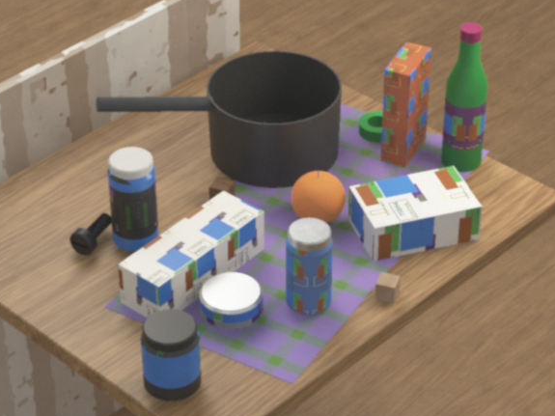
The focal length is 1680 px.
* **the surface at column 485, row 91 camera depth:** 8 feet
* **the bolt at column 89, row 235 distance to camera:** 8 feet
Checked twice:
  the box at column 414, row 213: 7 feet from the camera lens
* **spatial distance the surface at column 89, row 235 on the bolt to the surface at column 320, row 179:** 1 foot
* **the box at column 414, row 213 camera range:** 7 feet
